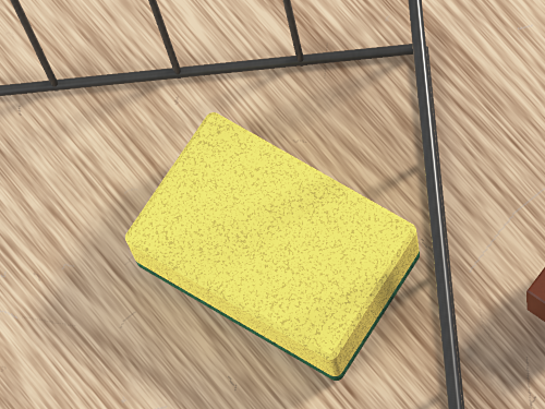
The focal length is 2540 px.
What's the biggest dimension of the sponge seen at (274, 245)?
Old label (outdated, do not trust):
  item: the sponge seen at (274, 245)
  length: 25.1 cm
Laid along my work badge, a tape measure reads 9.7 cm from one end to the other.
10.7 cm
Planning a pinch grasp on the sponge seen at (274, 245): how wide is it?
7.1 cm
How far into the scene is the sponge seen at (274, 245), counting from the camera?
105.4 cm
